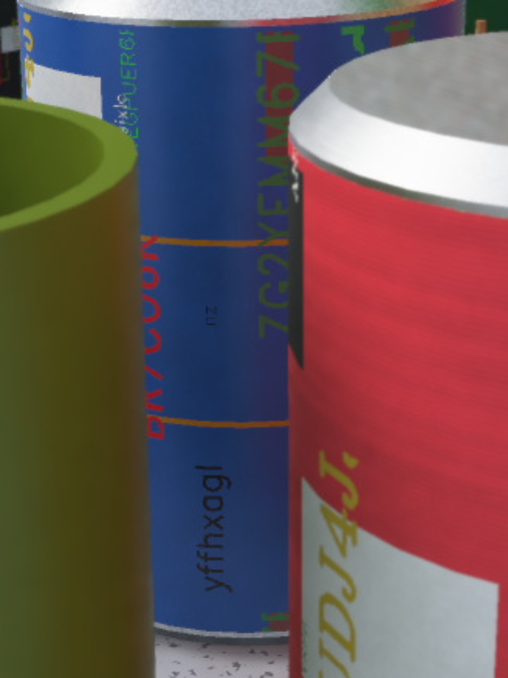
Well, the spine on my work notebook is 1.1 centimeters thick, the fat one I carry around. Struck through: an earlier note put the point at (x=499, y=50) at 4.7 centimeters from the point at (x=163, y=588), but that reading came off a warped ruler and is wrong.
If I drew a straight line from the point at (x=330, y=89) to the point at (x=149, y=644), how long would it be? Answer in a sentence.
The distance is about 5.9 centimeters.

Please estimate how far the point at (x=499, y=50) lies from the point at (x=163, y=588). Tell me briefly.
roughly 12 centimeters

